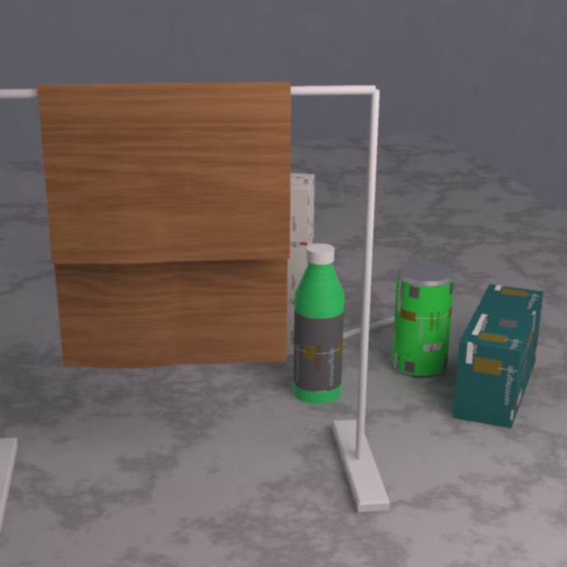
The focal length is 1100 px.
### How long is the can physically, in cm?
13.3

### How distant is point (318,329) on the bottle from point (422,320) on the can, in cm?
13.7

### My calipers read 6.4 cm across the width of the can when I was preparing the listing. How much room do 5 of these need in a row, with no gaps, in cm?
32

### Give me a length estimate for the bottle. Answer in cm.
17.9

